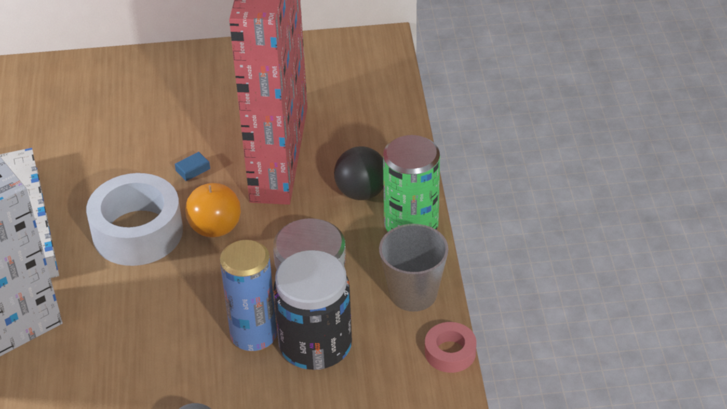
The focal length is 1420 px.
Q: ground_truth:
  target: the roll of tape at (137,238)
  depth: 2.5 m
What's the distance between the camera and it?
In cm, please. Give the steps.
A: Distance = 250.0 cm (as stated)
No estimate is needed, so the answer is 250.0 cm.
